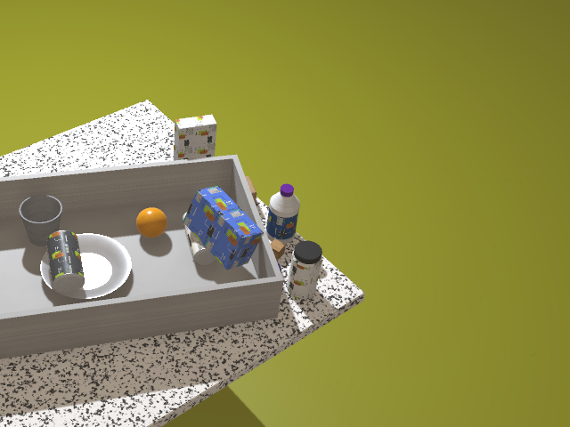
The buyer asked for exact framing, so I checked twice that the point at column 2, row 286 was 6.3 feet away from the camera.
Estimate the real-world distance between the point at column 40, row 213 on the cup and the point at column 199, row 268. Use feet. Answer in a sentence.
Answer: As the crow flies, the point at column 40, row 213 on the cup to the point at column 199, row 268 is 1.2 feet.
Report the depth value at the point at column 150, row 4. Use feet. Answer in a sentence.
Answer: The z-distance from the camera to the point at column 150, row 4 is 13.9 feet.
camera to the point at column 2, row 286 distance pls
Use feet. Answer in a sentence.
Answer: The point at column 2, row 286 is at a depth of 6.3 feet.
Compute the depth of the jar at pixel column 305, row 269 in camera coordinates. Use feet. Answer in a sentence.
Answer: The camera depth at the jar at pixel column 305, row 269 is 6.3 feet.
